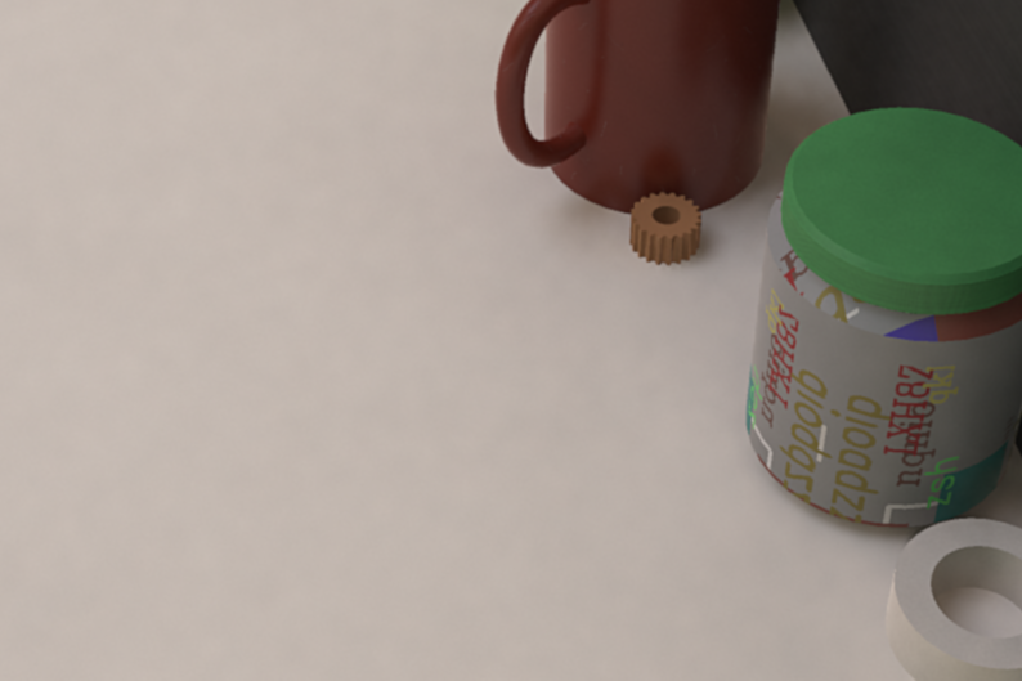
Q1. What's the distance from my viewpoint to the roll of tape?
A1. Close to 547 mm.

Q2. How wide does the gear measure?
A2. About 24 mm.

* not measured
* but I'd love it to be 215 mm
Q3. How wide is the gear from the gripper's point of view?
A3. 24 mm

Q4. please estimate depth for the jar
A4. I'd estimate 514 mm.

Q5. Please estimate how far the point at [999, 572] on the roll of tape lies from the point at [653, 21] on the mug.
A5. Approximately 206 mm.

